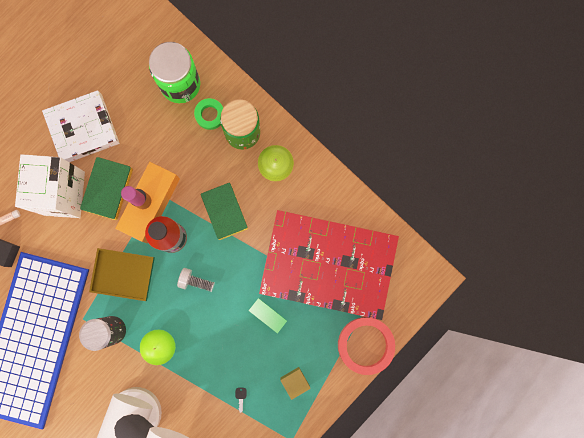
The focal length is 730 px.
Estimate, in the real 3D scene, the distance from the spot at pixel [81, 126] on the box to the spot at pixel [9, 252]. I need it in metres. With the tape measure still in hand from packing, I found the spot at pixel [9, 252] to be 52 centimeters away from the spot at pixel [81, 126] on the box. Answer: 0.52
